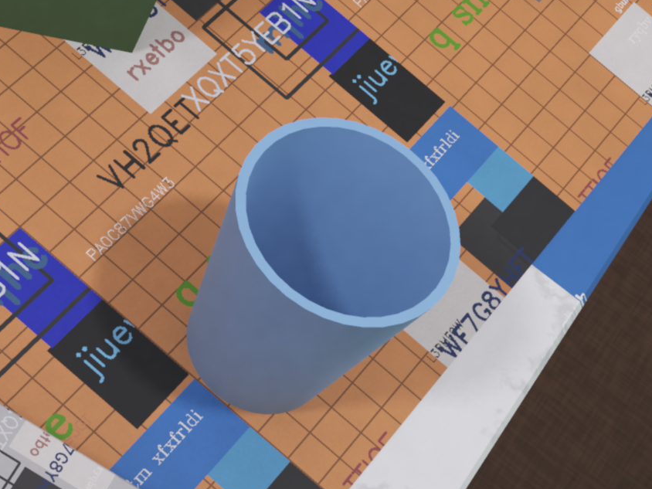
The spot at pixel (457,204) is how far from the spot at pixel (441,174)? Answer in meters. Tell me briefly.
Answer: Around 0.012 m, point to point.
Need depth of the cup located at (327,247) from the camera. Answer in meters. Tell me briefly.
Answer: Looks like 0.571 m.
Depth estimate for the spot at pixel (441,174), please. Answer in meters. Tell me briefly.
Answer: Depth: 0.641 m.
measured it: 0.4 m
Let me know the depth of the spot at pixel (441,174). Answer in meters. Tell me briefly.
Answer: The camera is 0.4 m from the spot at pixel (441,174).
